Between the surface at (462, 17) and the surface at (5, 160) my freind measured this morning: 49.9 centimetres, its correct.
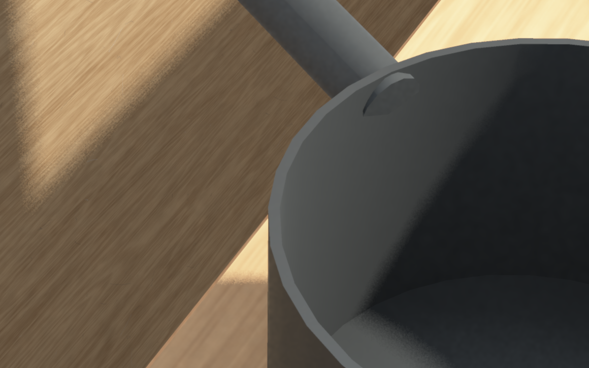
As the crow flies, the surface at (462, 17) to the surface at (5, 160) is 49.9 centimetres.
